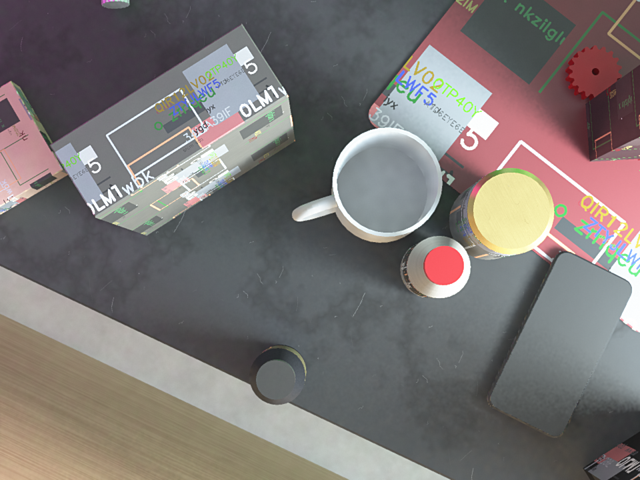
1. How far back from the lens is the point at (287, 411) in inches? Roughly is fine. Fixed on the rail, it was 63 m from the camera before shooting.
I think there's been a mix-up: it looks like 63 inches, not 63 m.
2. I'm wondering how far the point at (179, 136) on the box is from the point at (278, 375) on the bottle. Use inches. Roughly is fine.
Around 8 inches.
